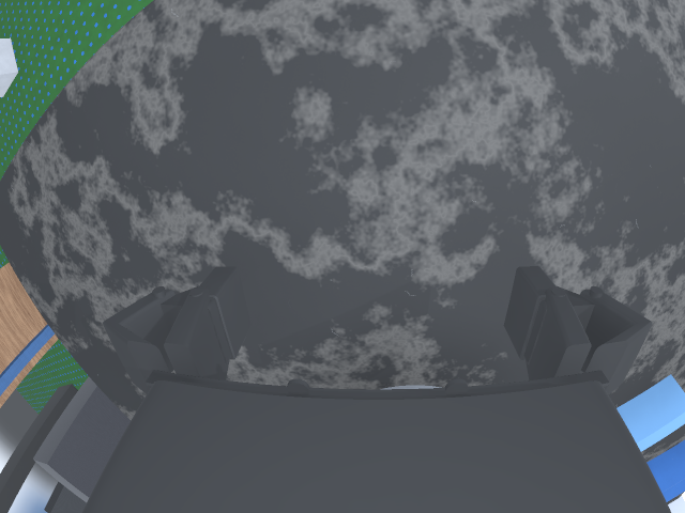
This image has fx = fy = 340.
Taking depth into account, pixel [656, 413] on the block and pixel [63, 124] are 16.1 inches apart.
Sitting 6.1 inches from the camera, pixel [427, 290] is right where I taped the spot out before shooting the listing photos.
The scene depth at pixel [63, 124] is 5.2 inches.
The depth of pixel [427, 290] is 6.1 inches.
